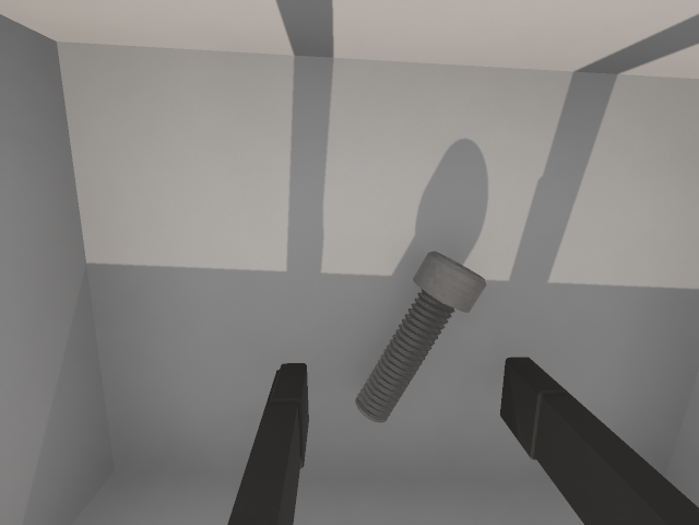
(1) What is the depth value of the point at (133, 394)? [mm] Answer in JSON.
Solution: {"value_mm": 117}
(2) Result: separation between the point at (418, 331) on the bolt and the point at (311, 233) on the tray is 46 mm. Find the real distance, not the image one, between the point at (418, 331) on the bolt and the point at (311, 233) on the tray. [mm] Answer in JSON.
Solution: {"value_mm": 46}
